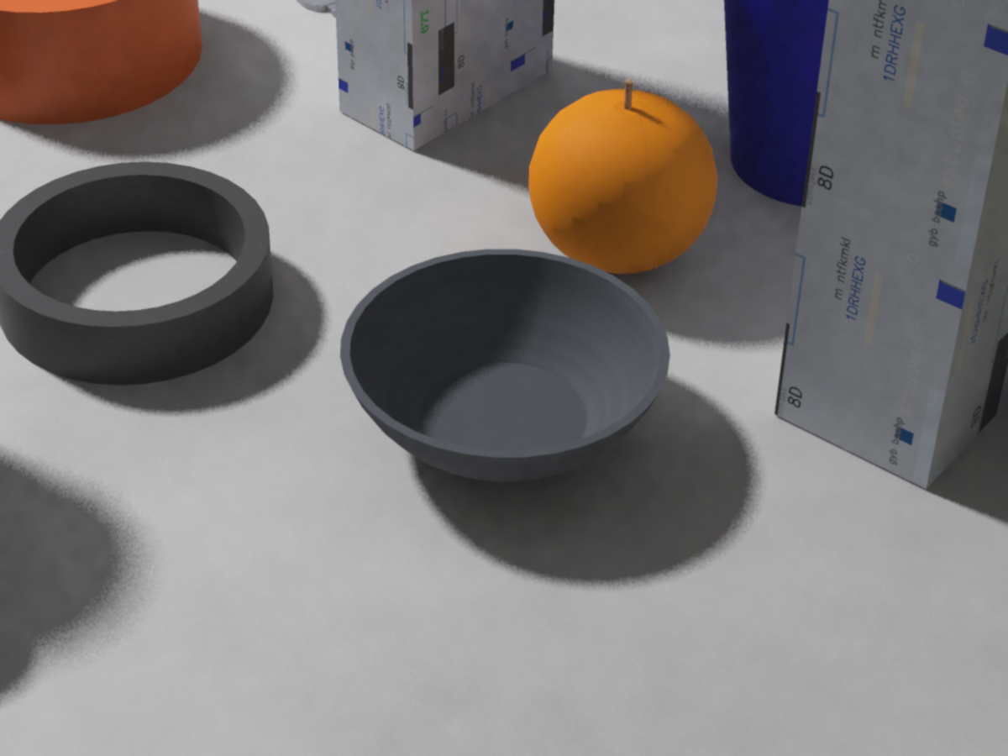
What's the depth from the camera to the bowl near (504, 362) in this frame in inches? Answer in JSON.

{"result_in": 26.7}

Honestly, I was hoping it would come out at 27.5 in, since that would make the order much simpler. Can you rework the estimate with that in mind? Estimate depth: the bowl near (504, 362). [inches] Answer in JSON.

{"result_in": 26.7}

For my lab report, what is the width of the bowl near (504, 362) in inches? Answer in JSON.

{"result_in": 3.9}

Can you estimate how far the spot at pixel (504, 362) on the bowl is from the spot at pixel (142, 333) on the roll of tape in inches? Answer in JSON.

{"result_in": 4.6}

